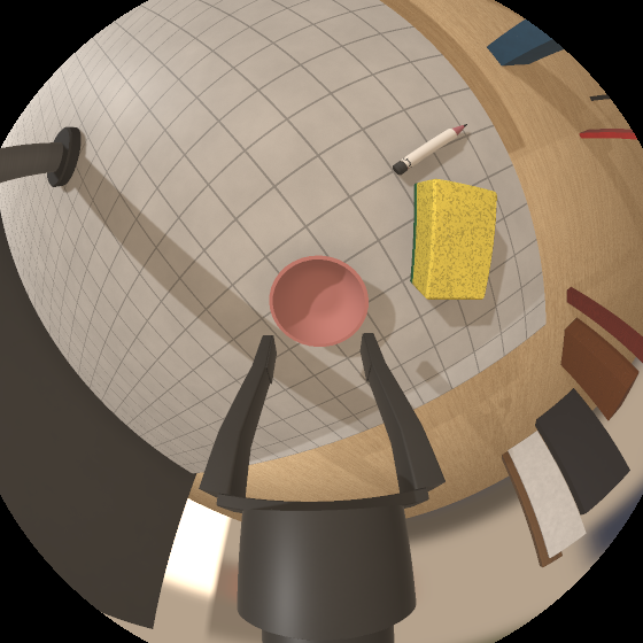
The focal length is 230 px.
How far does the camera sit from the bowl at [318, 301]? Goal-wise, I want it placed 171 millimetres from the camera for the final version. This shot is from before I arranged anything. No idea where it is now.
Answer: Looks like 203 millimetres.
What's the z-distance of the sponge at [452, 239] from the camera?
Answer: It's about 136 millimetres away.
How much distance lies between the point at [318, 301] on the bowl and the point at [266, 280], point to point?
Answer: Close to 50 millimetres.
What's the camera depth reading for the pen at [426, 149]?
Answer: The pen at [426, 149] sits about 130 millimetres away.
